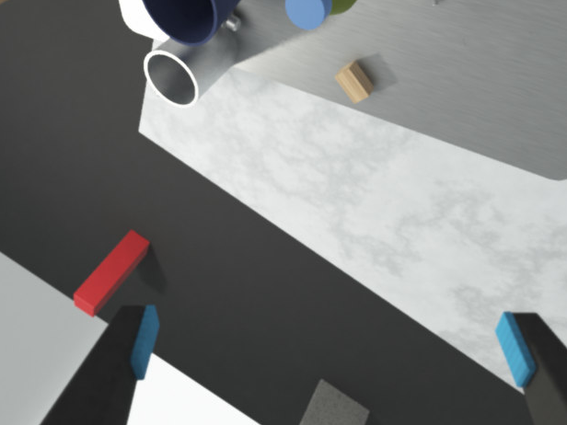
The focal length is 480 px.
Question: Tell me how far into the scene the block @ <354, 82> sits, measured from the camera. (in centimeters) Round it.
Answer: Approx. 51 cm.

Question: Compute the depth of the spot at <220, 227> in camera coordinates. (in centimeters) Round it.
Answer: Approx. 229 cm.

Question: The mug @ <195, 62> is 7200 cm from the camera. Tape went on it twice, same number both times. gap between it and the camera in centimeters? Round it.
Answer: 7200 cm can't be right. It looks like about 52 cm.

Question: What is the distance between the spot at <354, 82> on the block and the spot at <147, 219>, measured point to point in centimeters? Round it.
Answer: Approx. 223 cm.

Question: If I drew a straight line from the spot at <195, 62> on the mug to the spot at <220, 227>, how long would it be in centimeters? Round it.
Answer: Approx. 180 cm.

